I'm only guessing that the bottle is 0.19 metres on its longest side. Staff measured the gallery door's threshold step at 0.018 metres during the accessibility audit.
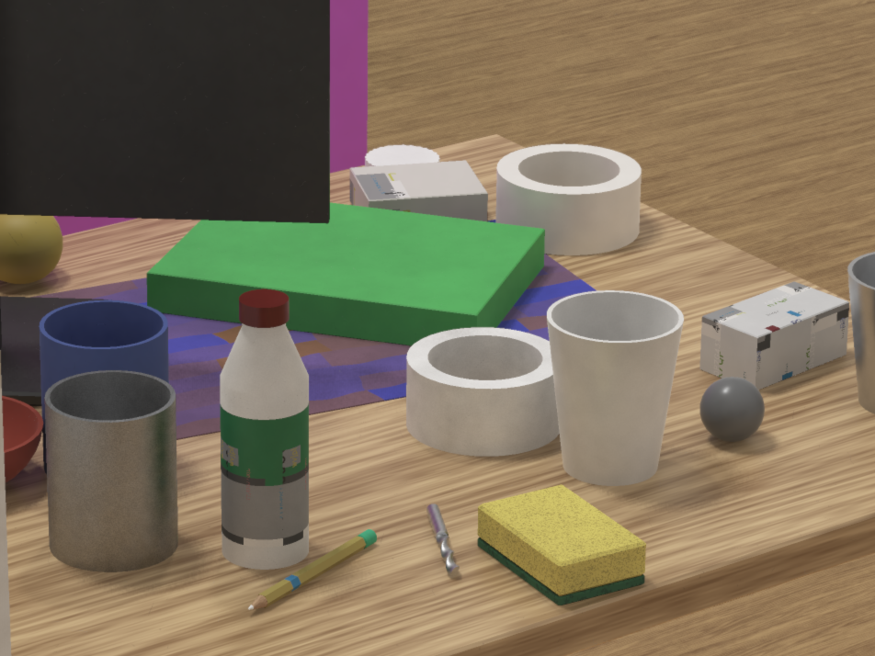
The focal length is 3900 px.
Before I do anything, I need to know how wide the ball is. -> ~0.04 metres.
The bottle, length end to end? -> ~0.17 metres.
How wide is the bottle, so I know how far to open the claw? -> ~0.05 metres.
